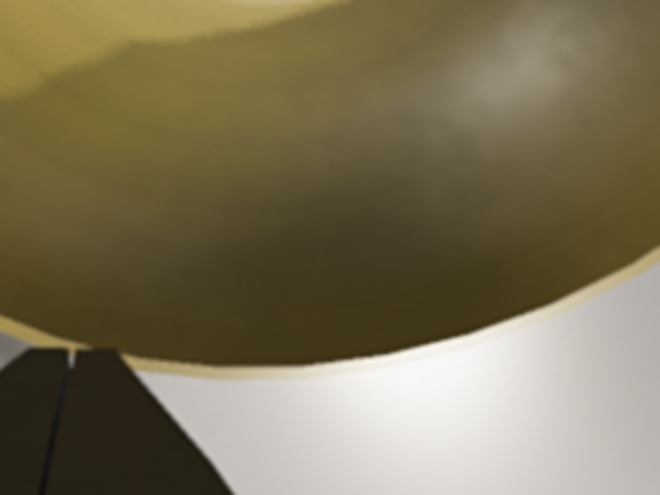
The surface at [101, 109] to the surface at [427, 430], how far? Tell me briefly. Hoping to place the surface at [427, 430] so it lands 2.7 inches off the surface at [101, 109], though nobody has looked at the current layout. About 5.4 inches, straight-line.
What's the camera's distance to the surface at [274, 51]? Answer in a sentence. That's 6.7 inches.
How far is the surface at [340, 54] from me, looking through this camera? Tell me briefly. Looks like 6.9 inches.
